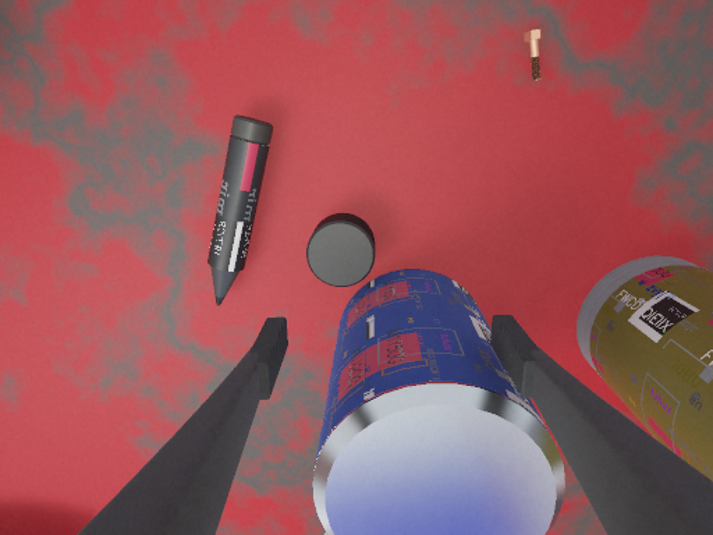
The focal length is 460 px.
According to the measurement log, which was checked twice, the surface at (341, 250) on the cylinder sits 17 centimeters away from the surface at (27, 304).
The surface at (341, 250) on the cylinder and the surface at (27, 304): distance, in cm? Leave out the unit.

17

